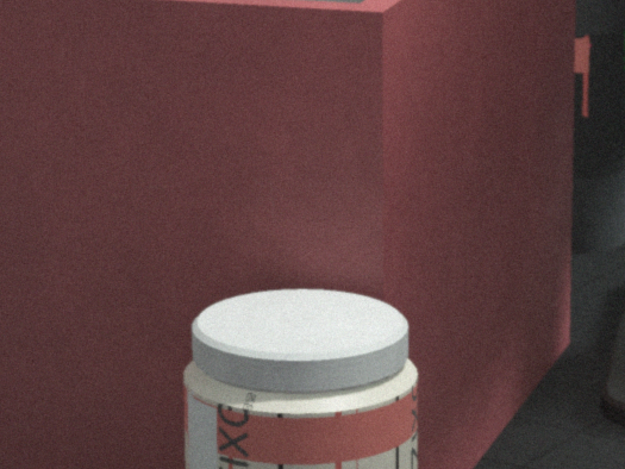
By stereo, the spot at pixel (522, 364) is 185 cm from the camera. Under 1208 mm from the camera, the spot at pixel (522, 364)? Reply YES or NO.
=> NO
